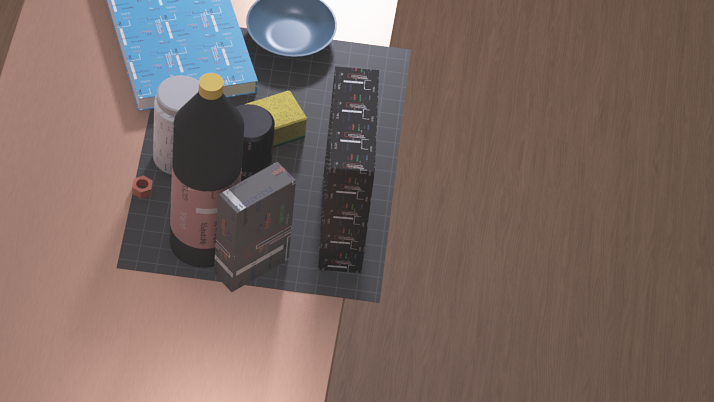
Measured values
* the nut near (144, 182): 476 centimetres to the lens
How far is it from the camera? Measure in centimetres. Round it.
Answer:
476 centimetres from the camera.
